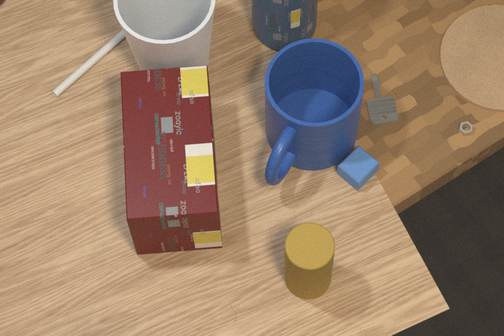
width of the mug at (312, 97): 7.1 centimeters
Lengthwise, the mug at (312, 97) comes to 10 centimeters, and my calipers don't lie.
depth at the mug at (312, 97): 94.3 centimeters
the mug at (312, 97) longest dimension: 10 centimeters
